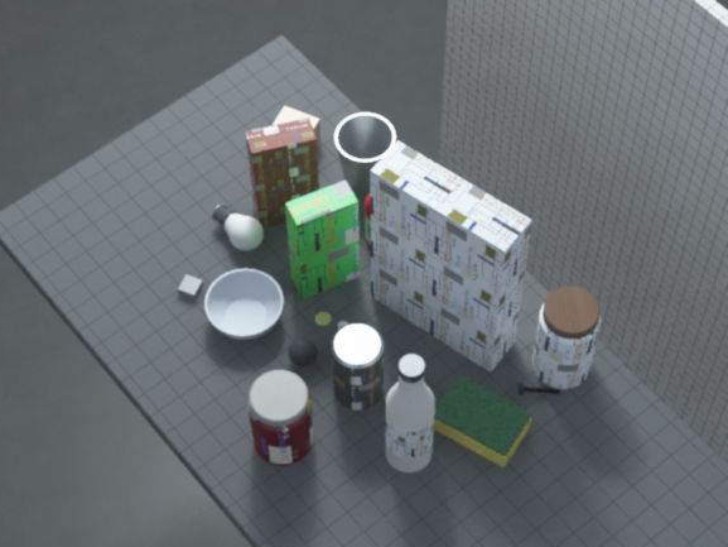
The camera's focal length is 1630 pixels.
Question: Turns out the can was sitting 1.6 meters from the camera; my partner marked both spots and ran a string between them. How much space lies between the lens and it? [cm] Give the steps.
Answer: Distance from the camera ≈ 160.0 cm, as given
Answer: 160.0 cm
